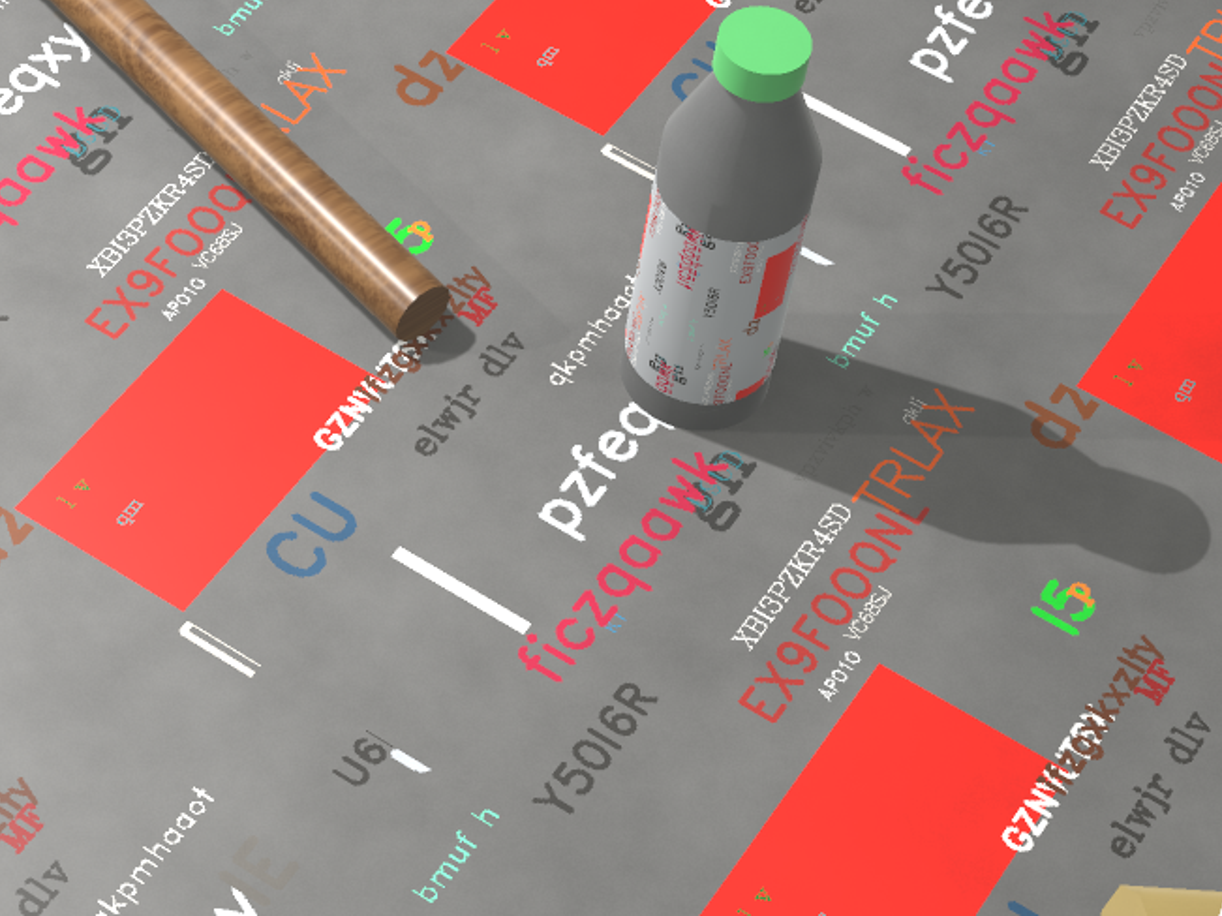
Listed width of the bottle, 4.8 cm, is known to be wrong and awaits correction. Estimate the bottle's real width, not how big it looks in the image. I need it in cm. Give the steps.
Depth ≈ 120.7 cm
Opposite edges: (650, 202), (803, 233)
Apparent size = sqrt((803 - 650)^2 + (233 - 202)^2) = 156 px
Focal length ≈ 3680 px
True size = depth * apparent size / focal length = 120.7 * 156 / 3680 = 5.1 cm
